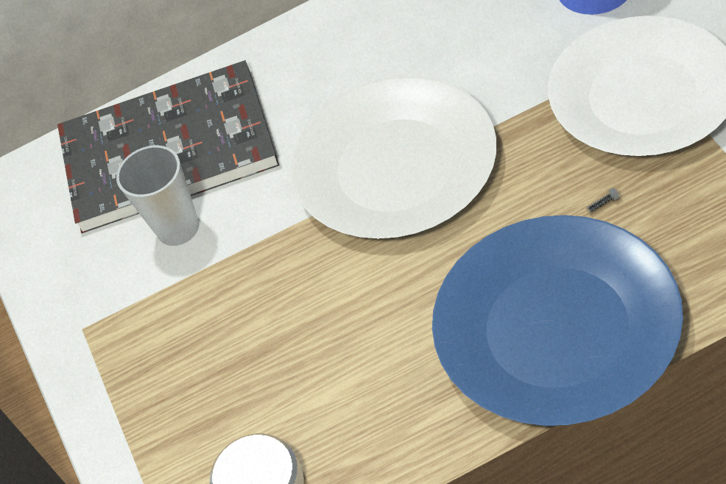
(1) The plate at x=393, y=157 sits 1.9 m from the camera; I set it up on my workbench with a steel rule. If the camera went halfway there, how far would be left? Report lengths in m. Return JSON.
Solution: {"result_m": 0.95}
